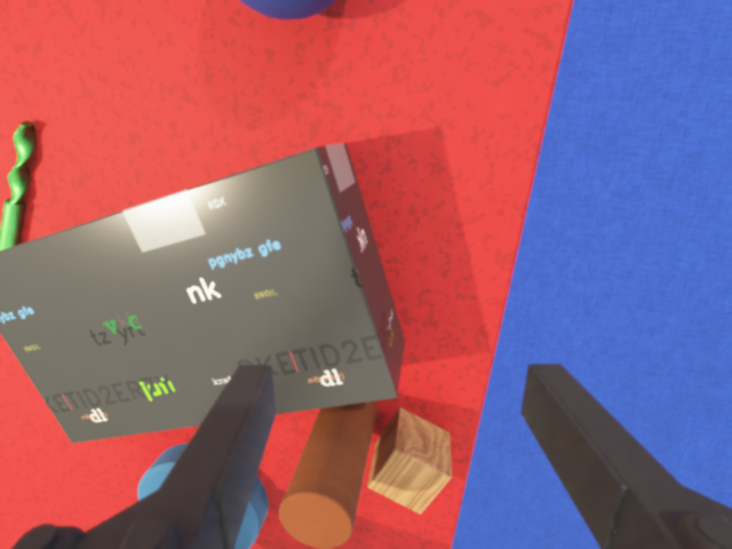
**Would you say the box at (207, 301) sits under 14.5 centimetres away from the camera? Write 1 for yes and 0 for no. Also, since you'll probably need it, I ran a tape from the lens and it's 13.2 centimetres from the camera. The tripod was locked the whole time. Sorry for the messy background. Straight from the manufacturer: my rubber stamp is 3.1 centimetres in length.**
1

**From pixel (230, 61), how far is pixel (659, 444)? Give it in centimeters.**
114.2

